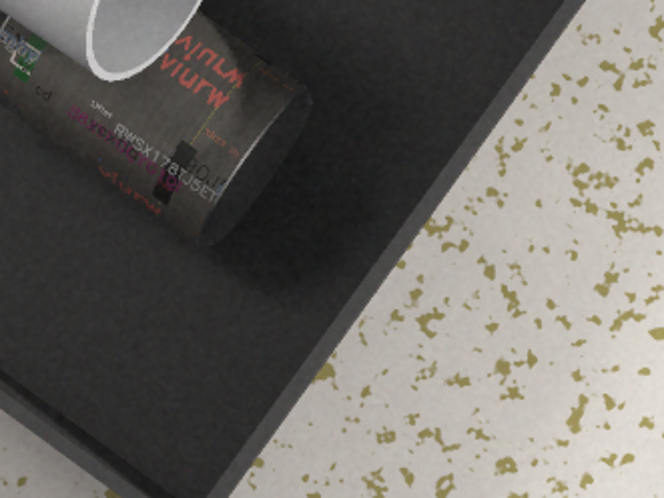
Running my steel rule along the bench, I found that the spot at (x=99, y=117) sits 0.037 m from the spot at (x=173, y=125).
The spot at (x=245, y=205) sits 0.731 m from the camera.
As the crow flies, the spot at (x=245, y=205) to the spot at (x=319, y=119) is 0.07 m.
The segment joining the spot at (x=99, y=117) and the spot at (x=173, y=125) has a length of 0.037 m.
